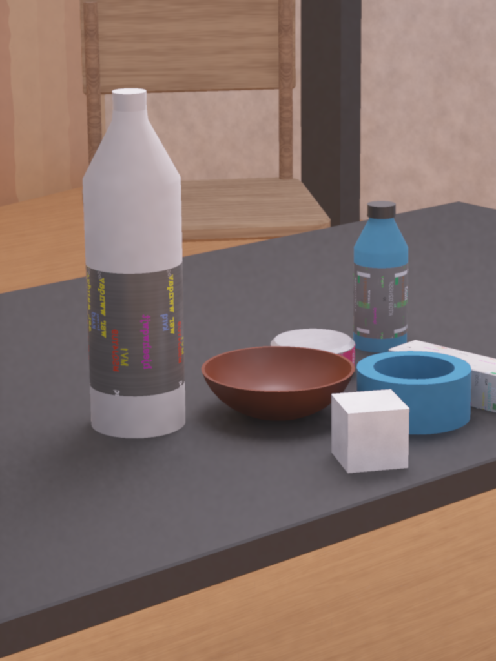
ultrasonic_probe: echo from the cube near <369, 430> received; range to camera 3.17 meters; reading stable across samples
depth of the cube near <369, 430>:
3.17 meters
